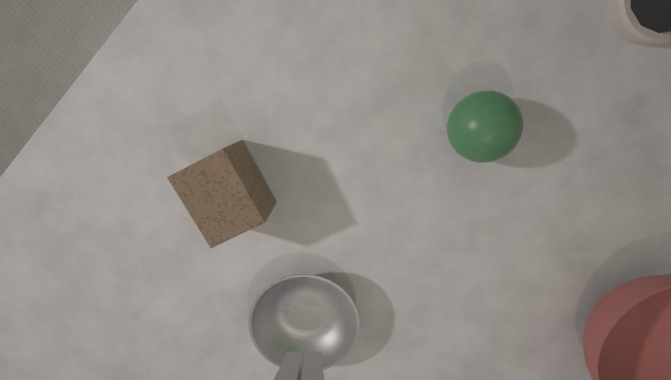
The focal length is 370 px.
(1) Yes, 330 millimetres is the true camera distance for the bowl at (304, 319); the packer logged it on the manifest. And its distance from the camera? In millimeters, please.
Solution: 330
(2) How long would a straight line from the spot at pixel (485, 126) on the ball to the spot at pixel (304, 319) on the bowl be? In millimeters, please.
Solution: 218
